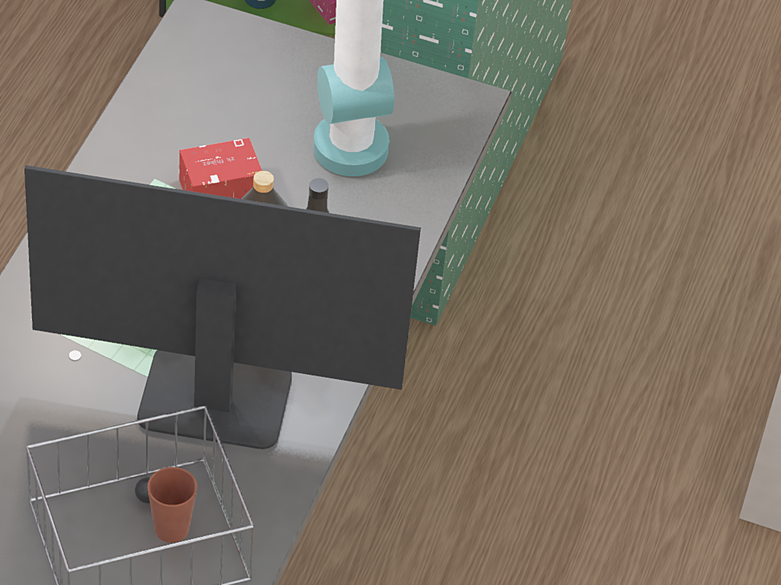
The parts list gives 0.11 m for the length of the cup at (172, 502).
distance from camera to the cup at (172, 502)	3.74 m
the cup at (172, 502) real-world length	0.11 m
